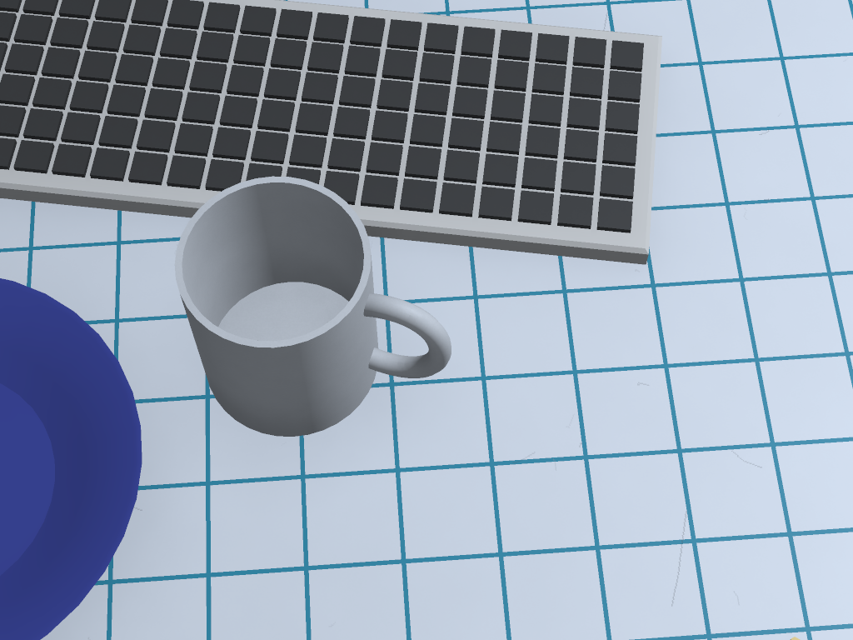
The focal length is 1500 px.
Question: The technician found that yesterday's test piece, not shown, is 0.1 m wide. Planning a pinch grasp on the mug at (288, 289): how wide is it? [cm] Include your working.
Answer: Depth ~ 62.8 cm
Endpoints: (197, 348), (371, 261)
Span in pixels = sqrt((371 - 197)**2 + (348 - 261)**2) = 195 px
Real span = depth * span in pixels / focal length = 62.8 * 195 / 1500 = 8.2 cm
